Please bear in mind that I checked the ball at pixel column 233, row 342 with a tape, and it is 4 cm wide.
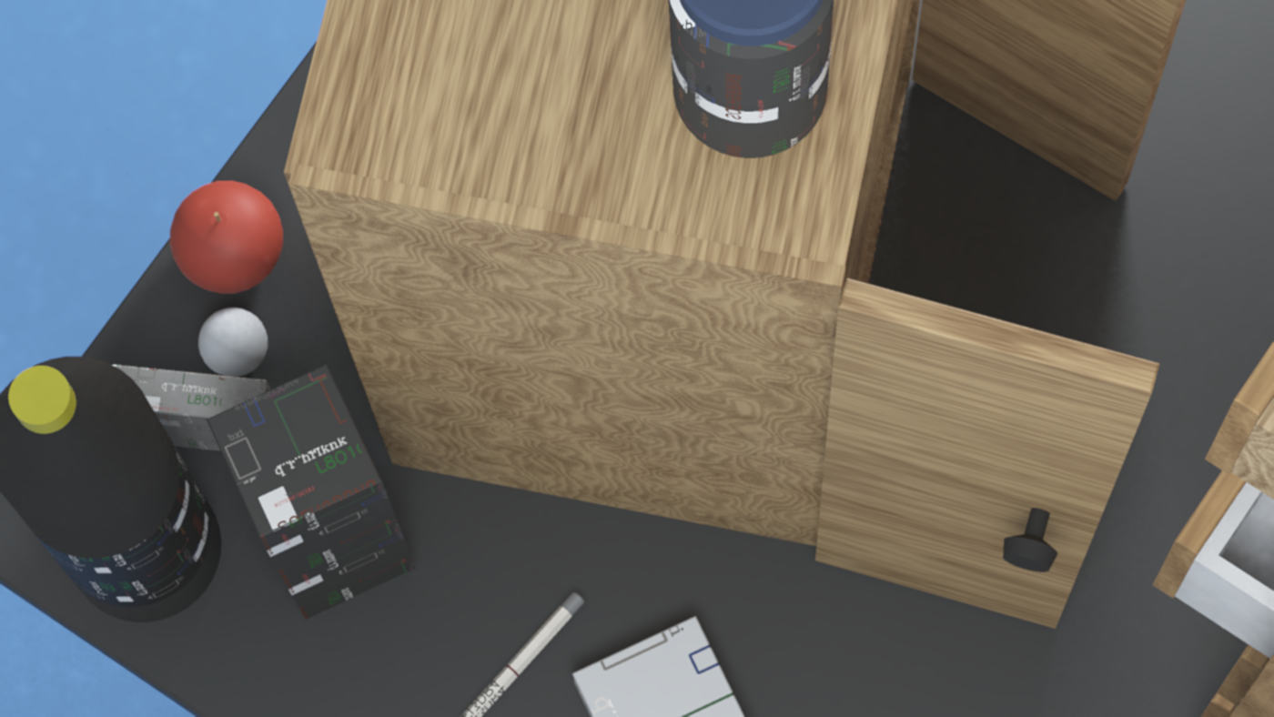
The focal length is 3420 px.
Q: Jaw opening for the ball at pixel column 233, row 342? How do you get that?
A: Physical size = 4.0 cm (from the question)
Answer: 4.0 cm
